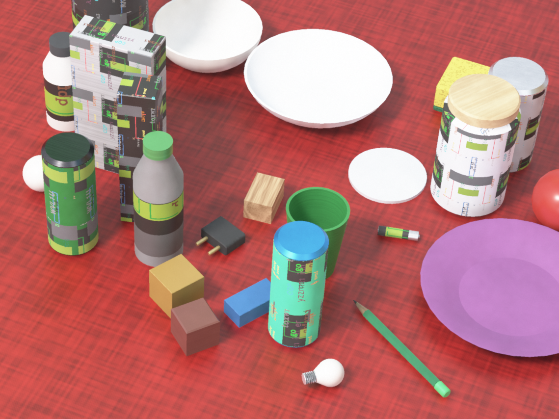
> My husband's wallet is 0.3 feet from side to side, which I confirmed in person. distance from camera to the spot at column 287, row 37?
6 feet
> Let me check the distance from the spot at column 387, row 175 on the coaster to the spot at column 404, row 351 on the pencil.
0.9 feet
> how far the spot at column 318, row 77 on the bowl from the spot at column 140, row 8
0.8 feet
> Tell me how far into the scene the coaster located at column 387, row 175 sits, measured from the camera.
5.6 feet
